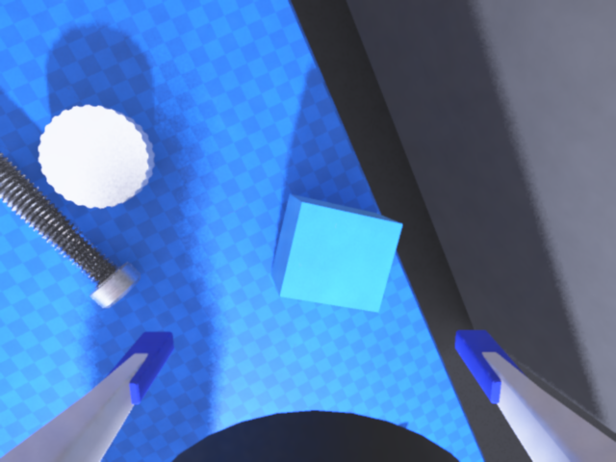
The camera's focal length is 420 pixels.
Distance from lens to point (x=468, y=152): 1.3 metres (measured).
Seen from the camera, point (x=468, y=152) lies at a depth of 1.3 metres.
